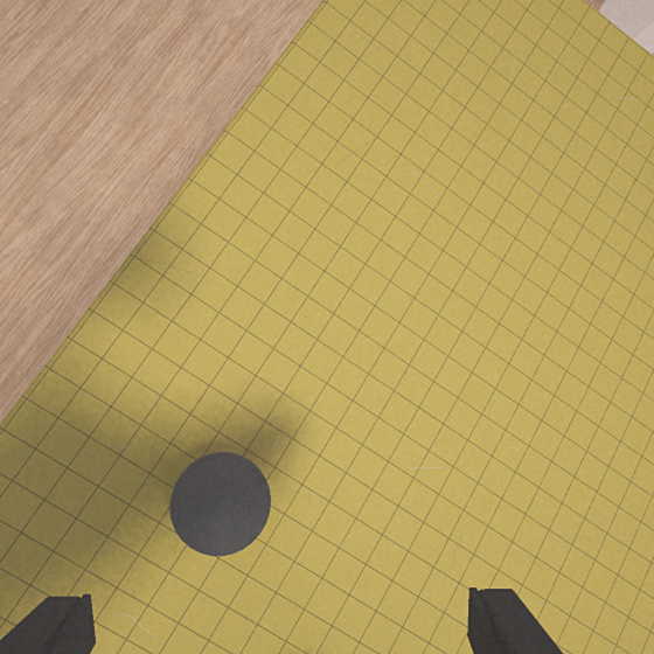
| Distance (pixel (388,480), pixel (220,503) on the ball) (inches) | 3.7 |
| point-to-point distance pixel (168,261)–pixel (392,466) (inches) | 5.9 |
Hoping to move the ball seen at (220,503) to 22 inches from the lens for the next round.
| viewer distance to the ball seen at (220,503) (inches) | 8.5 |
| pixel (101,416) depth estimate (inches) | 9.8 |
